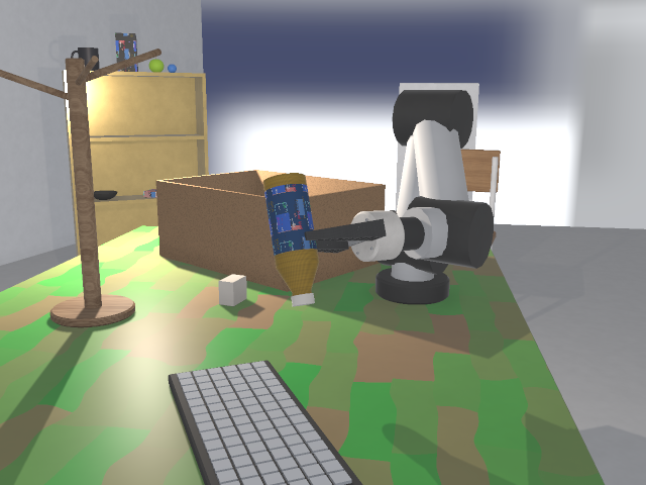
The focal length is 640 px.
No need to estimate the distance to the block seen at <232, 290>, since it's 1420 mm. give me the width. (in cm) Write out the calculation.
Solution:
Depth ≈ 142.0 cm (given)
Endpoints: (219, 290), (246, 289)
Apparent size = sqrt((246 - 219)^2 + (290 - 289)^2) = 27 px
Actual size = depth * apparent size / focal length = 142.0 * 27 / 640 = 6.0 cm
